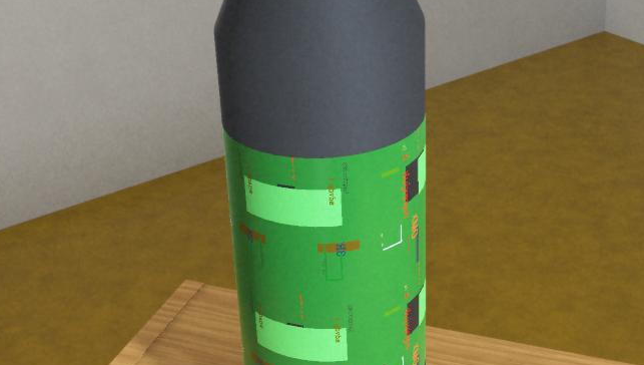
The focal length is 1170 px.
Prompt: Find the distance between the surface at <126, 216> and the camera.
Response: Around 364 centimeters

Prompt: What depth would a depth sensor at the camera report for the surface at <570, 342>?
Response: Around 295.9 centimeters

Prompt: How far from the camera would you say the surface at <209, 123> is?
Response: Around 390.8 centimeters

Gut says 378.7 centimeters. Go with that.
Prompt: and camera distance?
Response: Around 390.8 centimeters

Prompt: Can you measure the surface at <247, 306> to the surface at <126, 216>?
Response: Around 323.8 centimeters

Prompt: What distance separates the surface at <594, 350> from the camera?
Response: Around 292.5 centimeters

